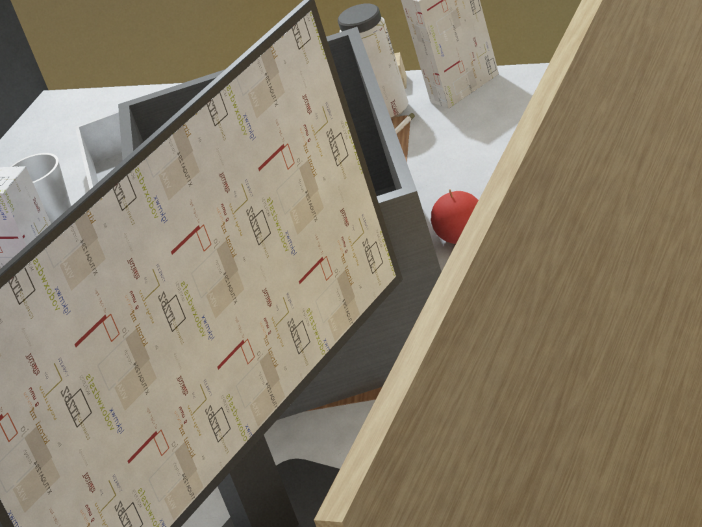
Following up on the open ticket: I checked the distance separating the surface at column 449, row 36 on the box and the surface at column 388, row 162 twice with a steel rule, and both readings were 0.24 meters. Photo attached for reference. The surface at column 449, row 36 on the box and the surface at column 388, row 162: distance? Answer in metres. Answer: 0.24 meters
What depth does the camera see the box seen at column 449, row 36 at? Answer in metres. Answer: ~2.29 meters
